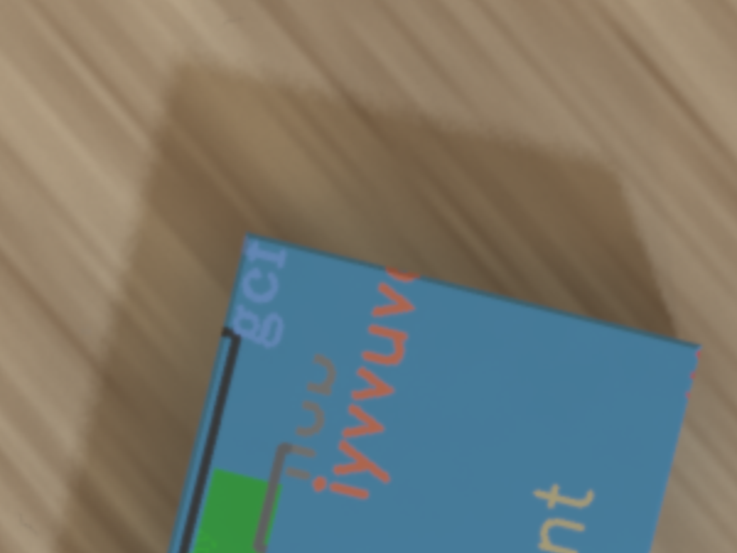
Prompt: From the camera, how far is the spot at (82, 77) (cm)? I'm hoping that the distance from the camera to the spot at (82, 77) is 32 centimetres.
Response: 43.6

